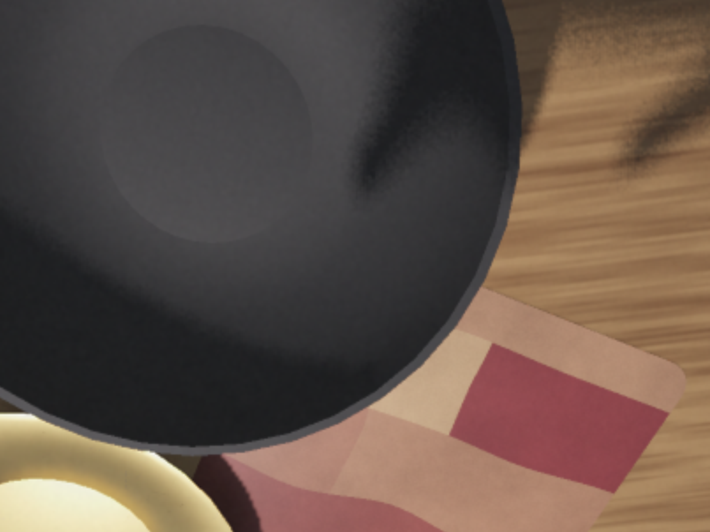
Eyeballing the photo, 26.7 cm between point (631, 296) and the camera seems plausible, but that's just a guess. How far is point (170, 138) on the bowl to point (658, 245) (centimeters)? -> roughly 17.2 cm
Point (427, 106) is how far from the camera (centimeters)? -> roughly 18.2 cm
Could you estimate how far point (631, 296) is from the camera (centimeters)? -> roughly 22.8 cm
